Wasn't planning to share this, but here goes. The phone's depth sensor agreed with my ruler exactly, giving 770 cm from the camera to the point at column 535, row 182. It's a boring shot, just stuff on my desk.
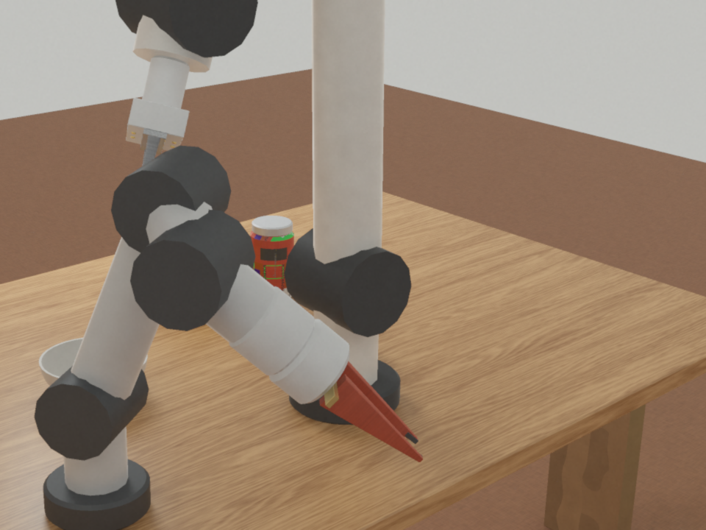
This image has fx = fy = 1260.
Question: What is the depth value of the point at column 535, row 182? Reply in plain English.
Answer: The camera is 770 cm from the point at column 535, row 182.

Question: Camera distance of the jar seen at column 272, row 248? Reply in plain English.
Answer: The depth is 252.1 cm.

